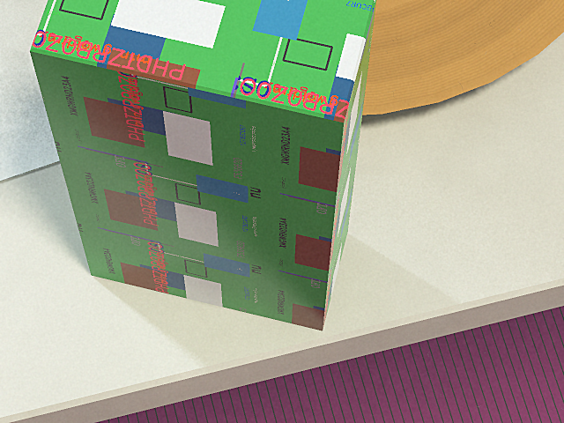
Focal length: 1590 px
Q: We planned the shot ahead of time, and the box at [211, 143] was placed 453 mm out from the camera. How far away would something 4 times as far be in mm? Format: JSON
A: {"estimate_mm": 1812}
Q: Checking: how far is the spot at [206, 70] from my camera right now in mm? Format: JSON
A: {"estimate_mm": 426}
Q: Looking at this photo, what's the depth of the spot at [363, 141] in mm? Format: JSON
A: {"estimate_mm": 605}
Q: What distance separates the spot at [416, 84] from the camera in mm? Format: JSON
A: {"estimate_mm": 593}
